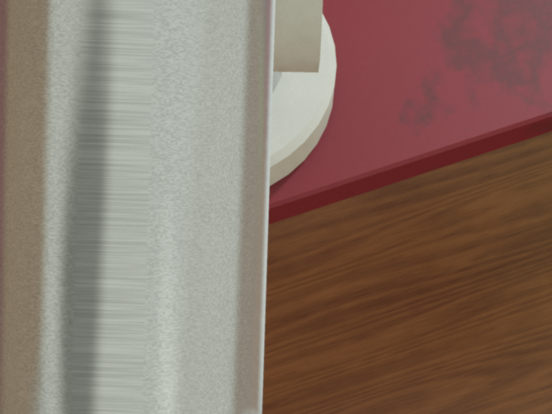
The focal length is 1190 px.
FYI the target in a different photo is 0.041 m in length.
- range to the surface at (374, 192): 1.526 m
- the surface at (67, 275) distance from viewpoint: 0.303 m
